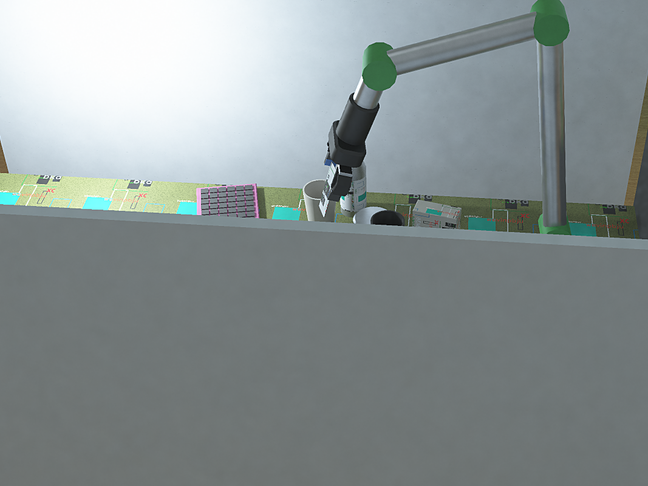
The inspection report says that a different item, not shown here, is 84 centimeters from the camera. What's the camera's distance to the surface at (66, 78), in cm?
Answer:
Along the camera's viewing axis, the surface at (66, 78) is 251 centimeters out.
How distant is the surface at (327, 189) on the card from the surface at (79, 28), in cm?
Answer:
The straight-line distance between the surface at (327, 189) on the card and the surface at (79, 28) is 86 centimeters.
